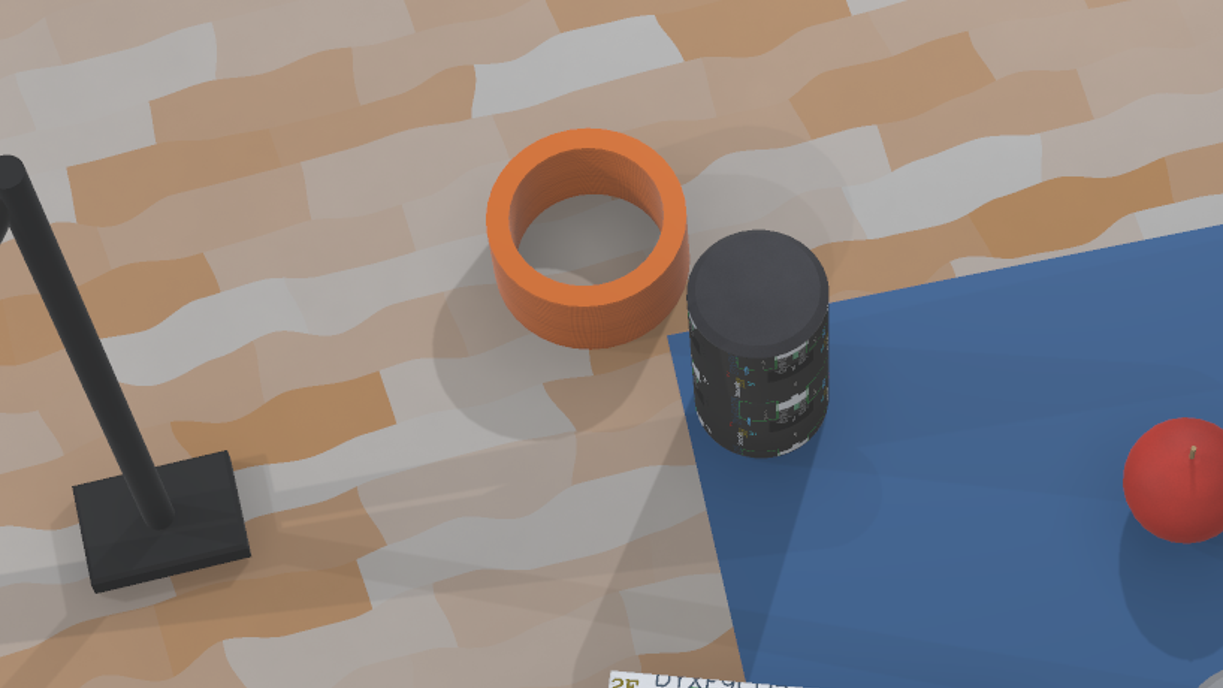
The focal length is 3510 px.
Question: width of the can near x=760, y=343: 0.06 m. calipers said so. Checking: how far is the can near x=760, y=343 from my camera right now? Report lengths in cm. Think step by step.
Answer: Physical size = 6.0 cm (your figure)
Endpoints: (691, 344), (829, 344)
Size in pixels = 829 - 691 = 138 px
Distance from the camera = focal length * physical size / size in pixels = 3510 * 6.0 / 138 = 152.6 cm
